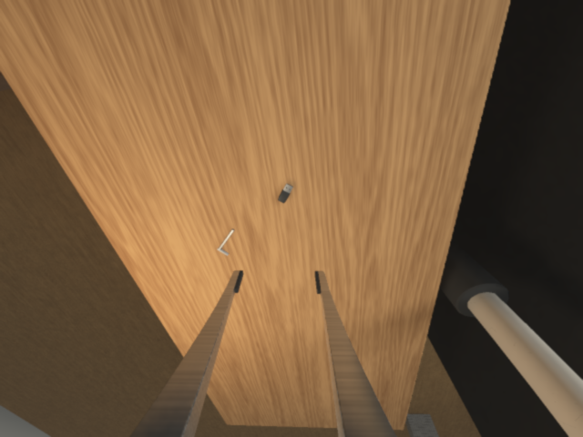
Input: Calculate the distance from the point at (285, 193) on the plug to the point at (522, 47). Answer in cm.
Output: approx. 60.3 cm
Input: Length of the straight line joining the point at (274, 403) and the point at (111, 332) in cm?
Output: approx. 202.1 cm
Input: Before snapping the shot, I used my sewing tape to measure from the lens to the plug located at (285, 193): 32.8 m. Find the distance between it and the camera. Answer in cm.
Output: I think there's been a mix-up: it looks like 32.8 cm, not 32.8 m.
